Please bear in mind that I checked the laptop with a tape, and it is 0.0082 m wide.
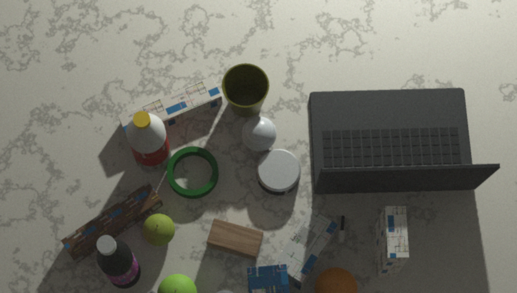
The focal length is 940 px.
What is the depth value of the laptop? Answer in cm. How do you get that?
0.0082 m can't be right, so I'll go by the picture.
Real span ≈ 30.5 cm
Opposite edges: (311, 143), (469, 138)
Apparent span = √((469 − 311)² + (143 − 138)²) = 158 px
Distance = focal length × real span ÷ apparent span = 940 × 30.5 ÷ 158 = 181.5 cm
